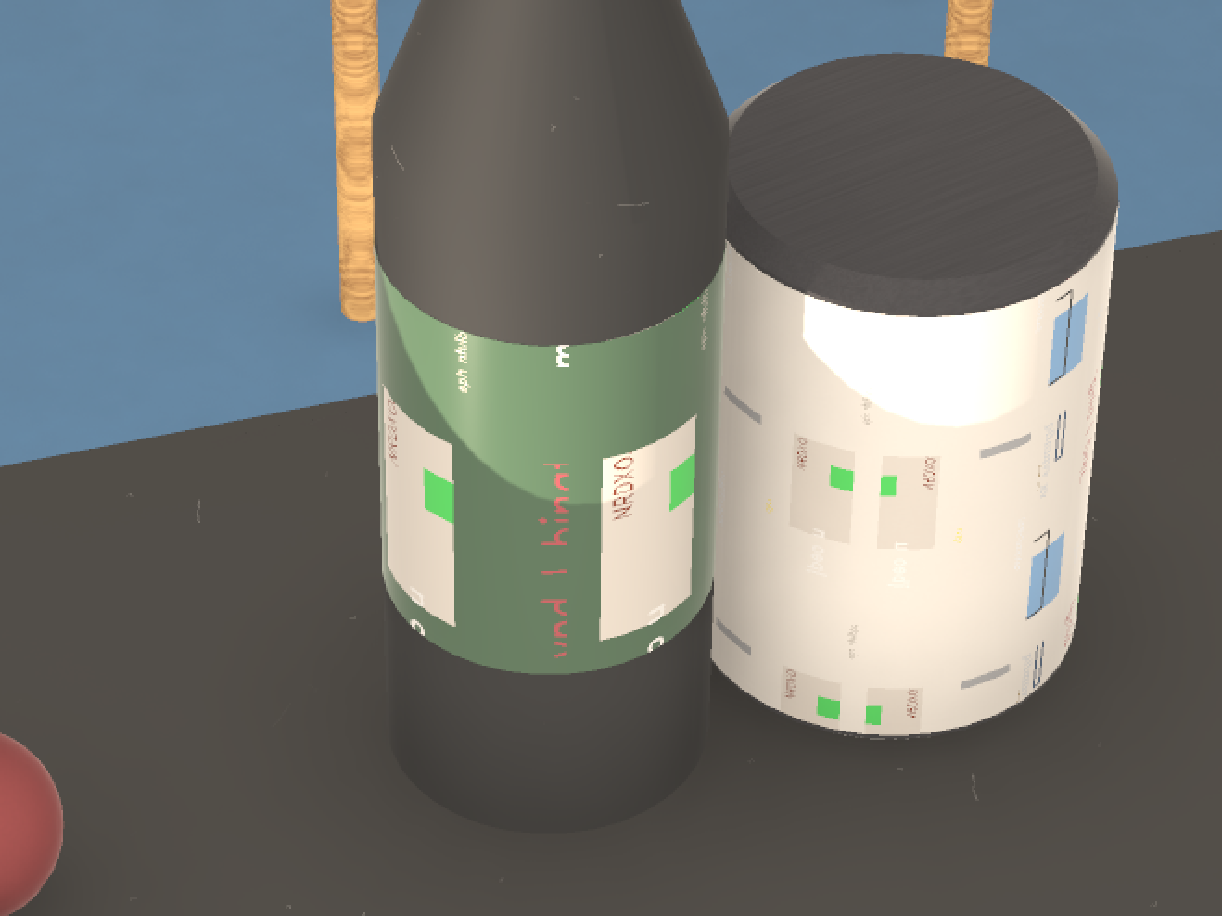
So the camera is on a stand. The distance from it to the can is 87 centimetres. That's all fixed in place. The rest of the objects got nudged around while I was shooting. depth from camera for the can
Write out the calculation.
Depth ~ 87.0 cm (given)
There's nothing to calculate: the depth is 87.0 cm.
